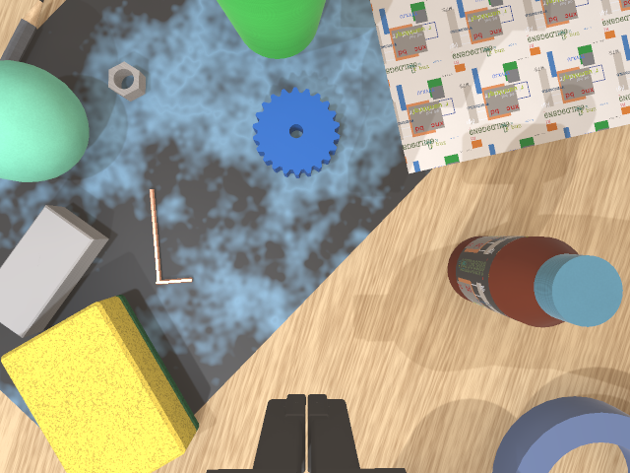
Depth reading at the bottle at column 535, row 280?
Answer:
6.8 inches
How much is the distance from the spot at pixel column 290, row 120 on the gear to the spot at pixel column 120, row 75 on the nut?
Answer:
4.6 inches
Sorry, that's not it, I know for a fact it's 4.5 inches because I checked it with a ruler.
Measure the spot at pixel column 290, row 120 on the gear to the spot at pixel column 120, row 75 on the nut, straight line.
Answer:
4.5 inches
